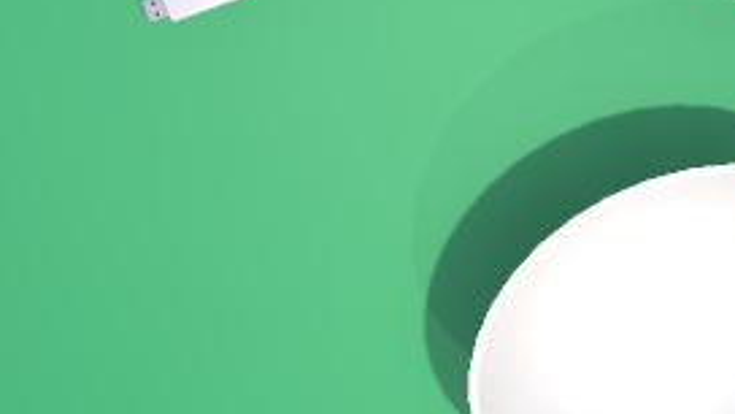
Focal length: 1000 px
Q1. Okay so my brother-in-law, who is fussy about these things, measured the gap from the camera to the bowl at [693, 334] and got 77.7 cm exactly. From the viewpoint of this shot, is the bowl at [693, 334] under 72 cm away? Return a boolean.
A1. False

